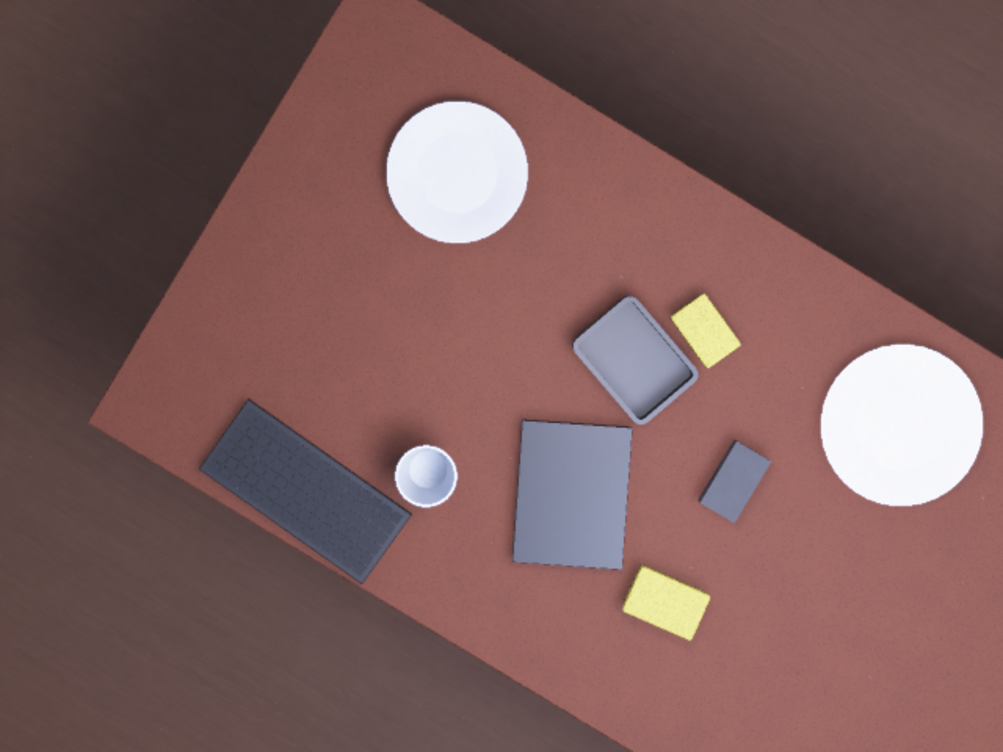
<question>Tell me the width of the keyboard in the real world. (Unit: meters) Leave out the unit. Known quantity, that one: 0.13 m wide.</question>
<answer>0.13</answer>
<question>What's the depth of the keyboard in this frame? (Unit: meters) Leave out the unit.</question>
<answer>3.41</answer>
